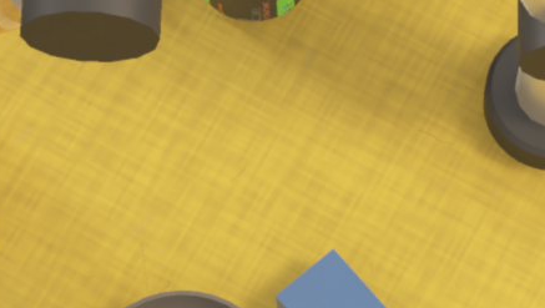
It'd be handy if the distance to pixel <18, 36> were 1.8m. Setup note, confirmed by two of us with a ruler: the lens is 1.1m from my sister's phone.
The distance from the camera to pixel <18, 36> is 1.66m.
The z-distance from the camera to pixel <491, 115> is 1.6m.
